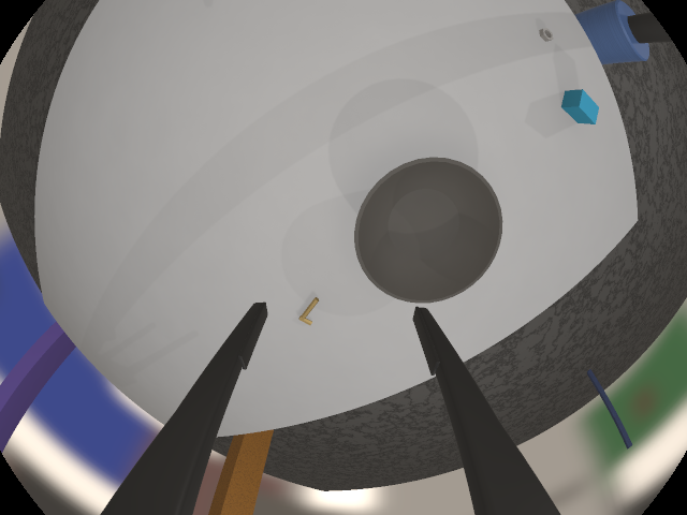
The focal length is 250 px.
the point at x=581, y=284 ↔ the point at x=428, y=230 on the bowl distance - 1651 mm
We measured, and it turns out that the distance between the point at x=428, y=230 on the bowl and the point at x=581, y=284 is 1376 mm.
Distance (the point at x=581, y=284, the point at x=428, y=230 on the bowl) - 1376 mm
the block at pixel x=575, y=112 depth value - 104 mm
